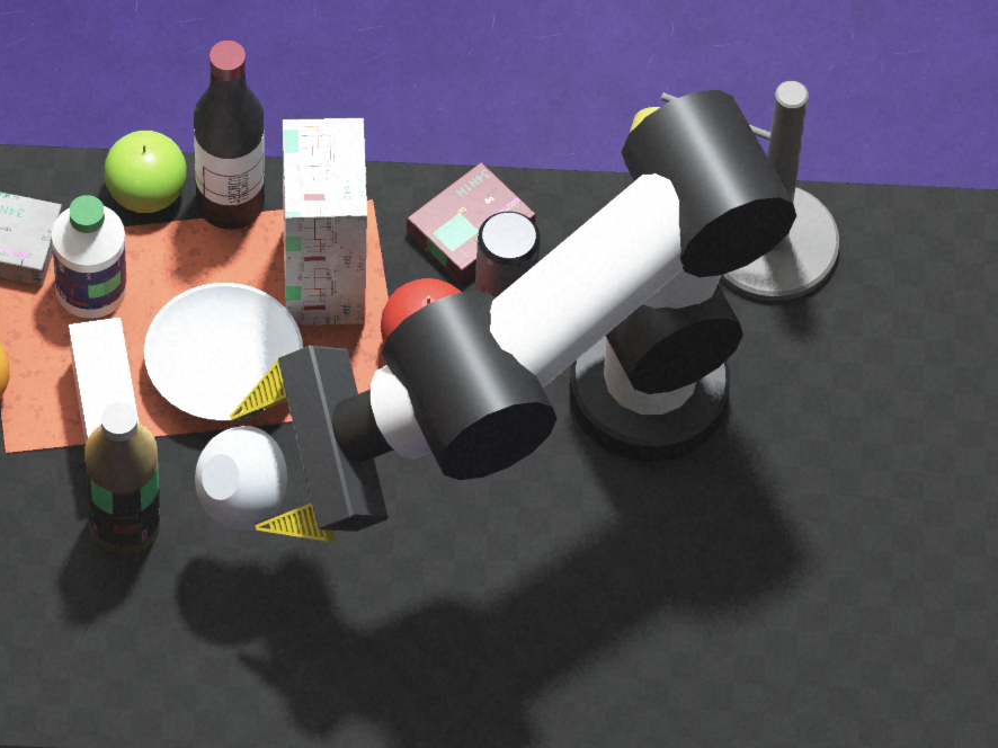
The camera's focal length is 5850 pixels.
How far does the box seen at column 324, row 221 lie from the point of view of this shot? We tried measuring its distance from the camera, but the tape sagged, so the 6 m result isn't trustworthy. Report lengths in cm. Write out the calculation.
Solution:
Actual span ≈ 7.0 cm
Opposite edges: (283, 221), (366, 221)
Span in the image = 366 - 283 = 83 px
Depth = focal length * actual span / span in the image = 5850 * 7.0 / 83 = 493.4 cm
